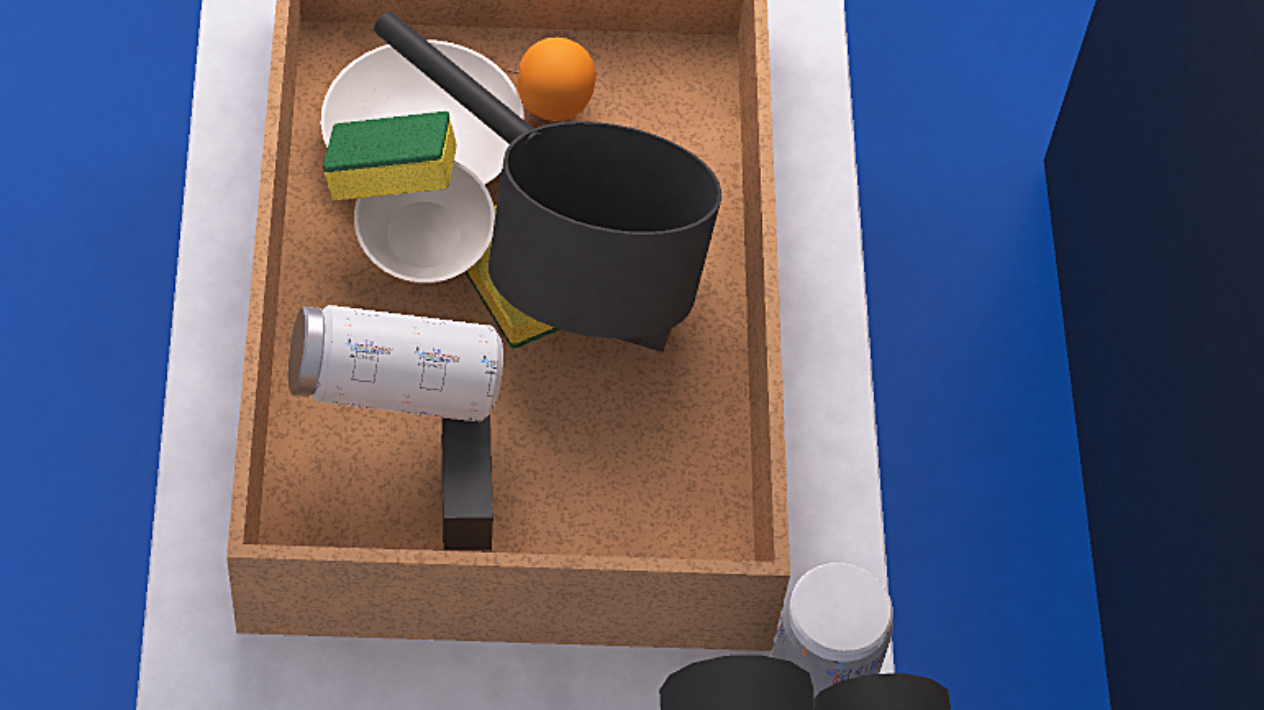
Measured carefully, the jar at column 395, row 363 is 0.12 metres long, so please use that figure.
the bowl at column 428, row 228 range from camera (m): 1.64
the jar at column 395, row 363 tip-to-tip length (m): 0.12
